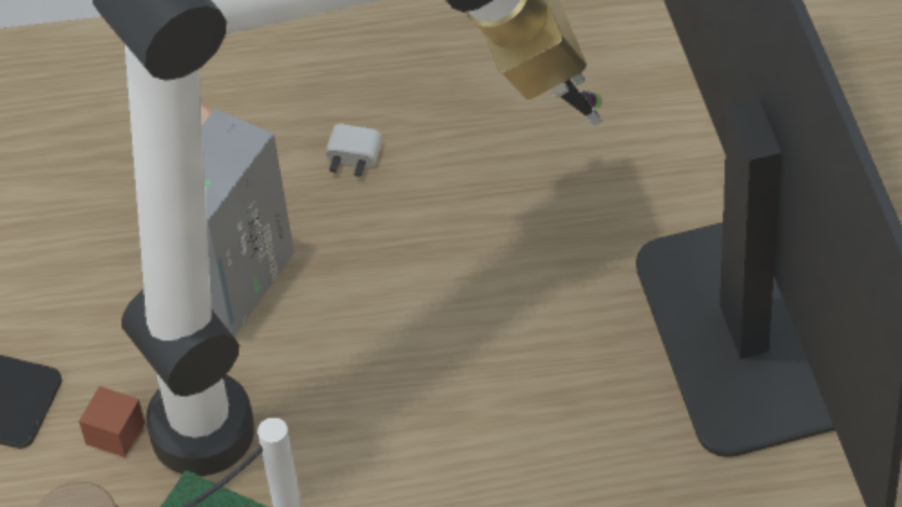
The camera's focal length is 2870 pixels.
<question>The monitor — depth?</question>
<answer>2.17 m.</answer>
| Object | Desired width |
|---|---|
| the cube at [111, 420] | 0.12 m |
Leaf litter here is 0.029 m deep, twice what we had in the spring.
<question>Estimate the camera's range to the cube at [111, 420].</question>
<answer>2.27 m.</answer>
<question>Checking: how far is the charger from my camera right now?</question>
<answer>2.46 m.</answer>
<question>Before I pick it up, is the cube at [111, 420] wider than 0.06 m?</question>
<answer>No.</answer>
